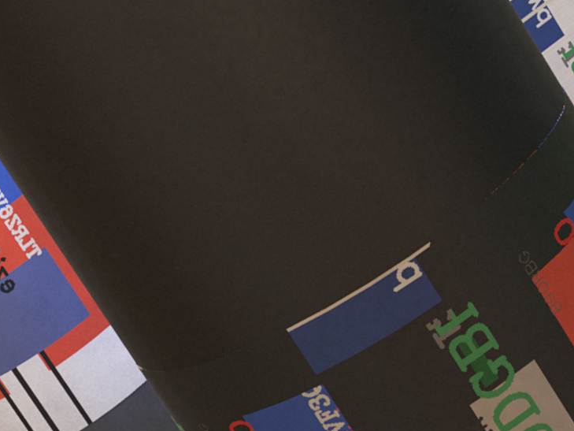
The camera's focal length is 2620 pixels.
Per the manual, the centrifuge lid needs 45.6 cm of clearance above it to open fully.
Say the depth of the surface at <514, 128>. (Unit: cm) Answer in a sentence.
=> The distance between the lens and the surface at <514, 128> is 42.3 cm.
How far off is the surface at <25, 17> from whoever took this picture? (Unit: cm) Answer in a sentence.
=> Measured from the camera, the surface at <25, 17> is 40.7 cm away.
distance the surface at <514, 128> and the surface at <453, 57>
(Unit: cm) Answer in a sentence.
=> The straight-line distance between the surface at <514, 128> and the surface at <453, 57> is 1.6 cm.
